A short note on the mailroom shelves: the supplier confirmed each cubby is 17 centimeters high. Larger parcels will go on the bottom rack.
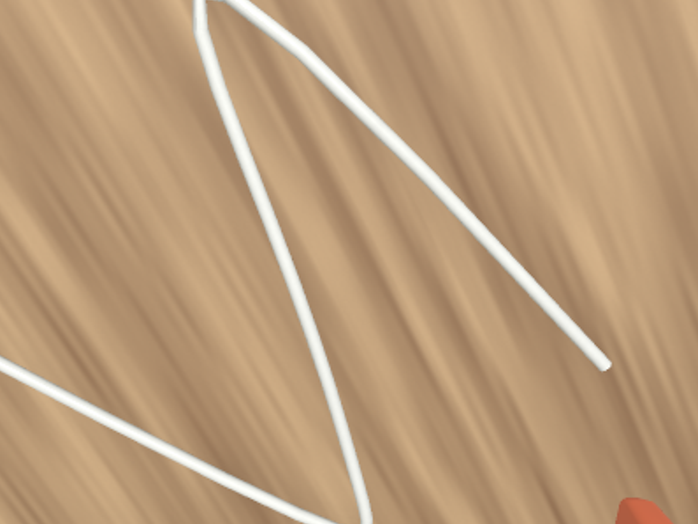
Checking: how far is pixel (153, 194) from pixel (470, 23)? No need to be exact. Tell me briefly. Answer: The direct distance between pixel (153, 194) and pixel (470, 23) works out to 7 centimeters.
